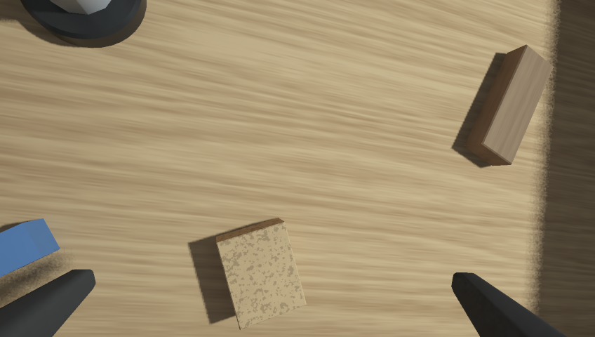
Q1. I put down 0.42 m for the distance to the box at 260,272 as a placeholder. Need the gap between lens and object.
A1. 0.27 m

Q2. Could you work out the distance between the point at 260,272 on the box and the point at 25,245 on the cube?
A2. 0.17 m

